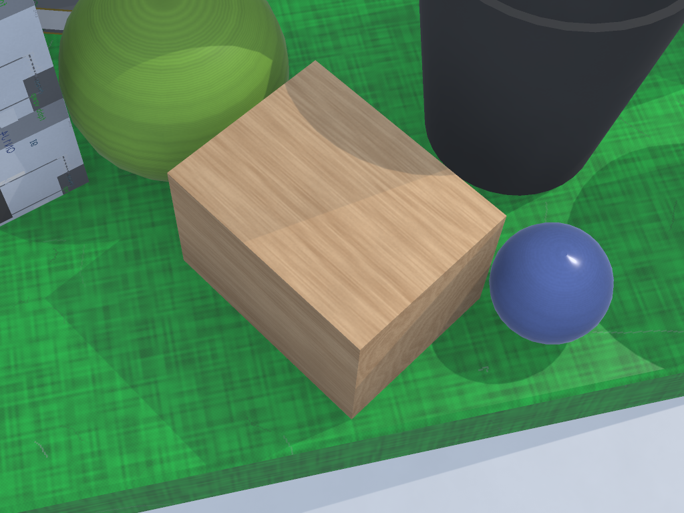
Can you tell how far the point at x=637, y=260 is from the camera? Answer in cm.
38 cm
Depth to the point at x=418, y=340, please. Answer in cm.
35 cm
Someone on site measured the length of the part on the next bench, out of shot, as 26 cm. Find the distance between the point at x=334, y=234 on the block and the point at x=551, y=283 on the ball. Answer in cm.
7 cm
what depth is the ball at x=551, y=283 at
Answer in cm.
33 cm
